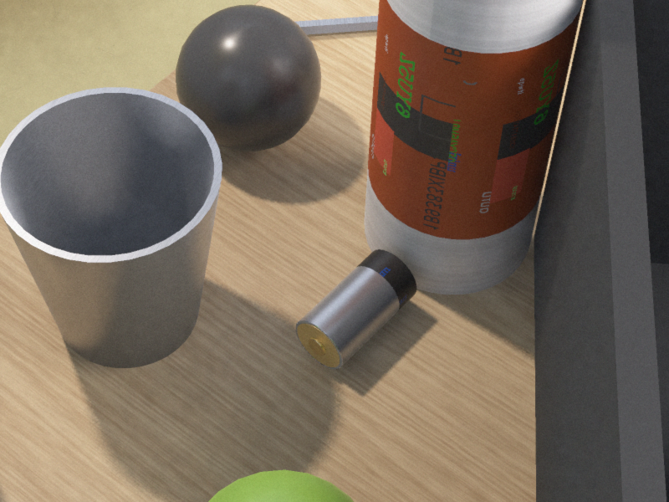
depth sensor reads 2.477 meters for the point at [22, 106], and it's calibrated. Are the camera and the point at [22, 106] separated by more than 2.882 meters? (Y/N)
N
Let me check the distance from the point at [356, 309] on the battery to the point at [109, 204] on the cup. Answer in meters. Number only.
0.153
